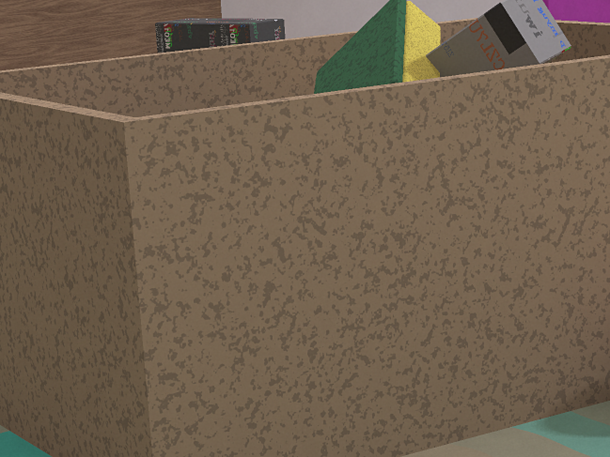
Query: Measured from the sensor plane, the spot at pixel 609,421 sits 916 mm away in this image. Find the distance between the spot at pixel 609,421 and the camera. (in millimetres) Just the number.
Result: 916
